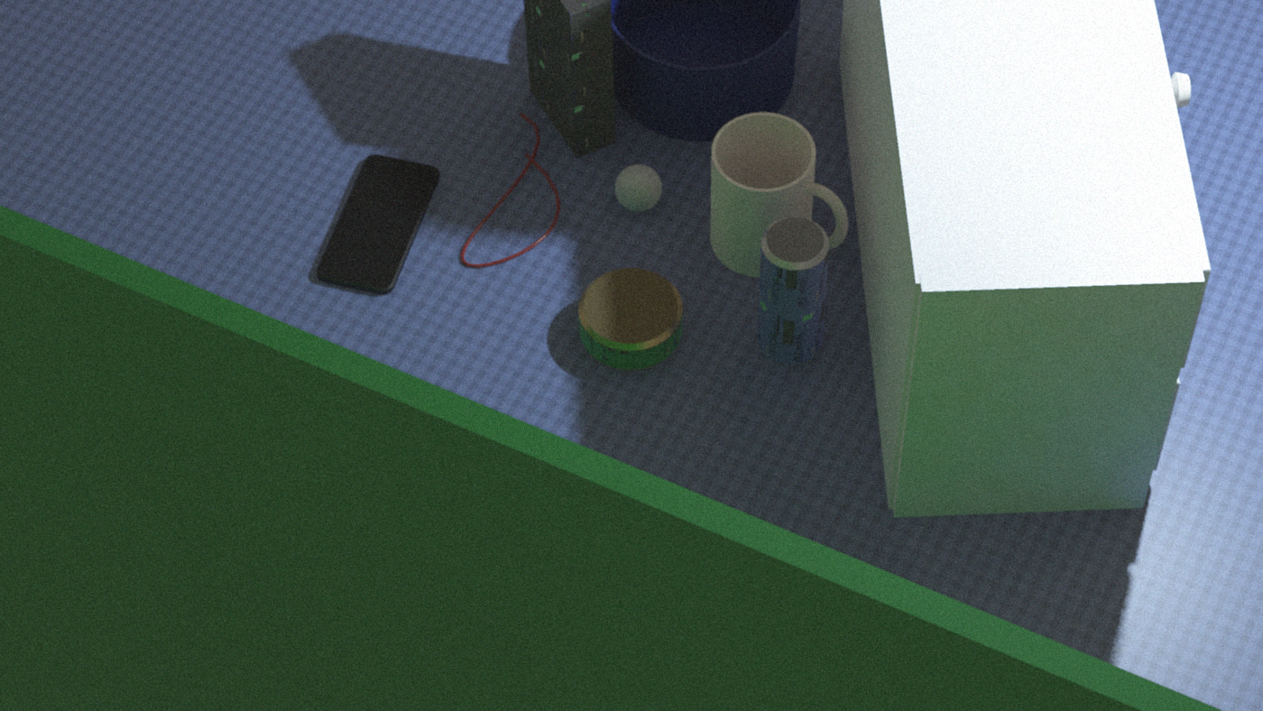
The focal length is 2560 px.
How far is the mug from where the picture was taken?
The mug sits about 215 cm away.

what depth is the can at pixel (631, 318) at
Its depth is about 208 cm.

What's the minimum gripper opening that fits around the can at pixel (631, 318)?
Approximately 8 cm.

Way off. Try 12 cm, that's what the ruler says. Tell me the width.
That's given as 12 cm.

